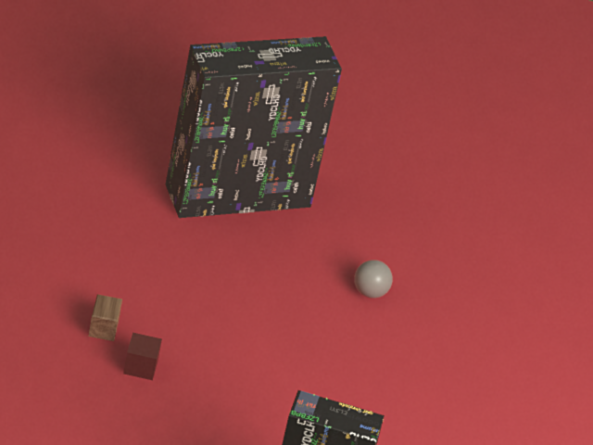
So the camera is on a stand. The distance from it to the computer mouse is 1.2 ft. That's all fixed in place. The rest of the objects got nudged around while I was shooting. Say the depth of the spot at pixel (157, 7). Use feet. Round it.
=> 12 ft
